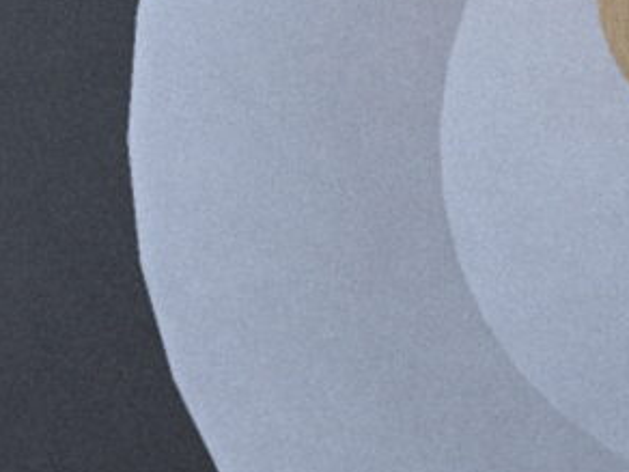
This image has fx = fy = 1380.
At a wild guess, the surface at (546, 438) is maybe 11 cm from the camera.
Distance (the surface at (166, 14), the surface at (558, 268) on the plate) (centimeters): 7
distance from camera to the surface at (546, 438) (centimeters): 20
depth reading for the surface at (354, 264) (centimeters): 19
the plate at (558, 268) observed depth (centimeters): 20
